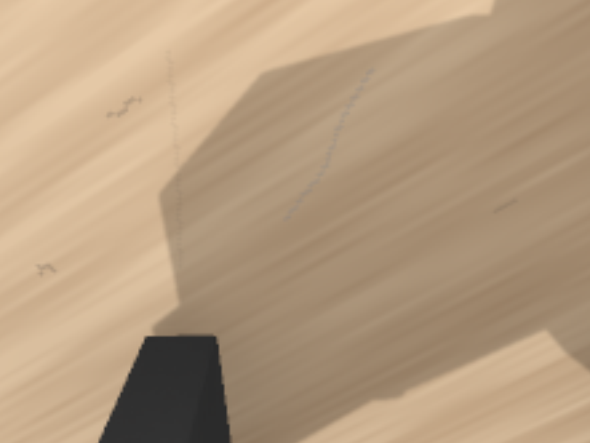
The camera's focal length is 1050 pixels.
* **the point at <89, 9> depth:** 3.8 inches
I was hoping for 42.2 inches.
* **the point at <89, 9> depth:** 3.8 inches
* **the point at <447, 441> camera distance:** 4.8 inches
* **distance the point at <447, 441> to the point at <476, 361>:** 0.5 inches
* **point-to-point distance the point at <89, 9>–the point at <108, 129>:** 0.5 inches
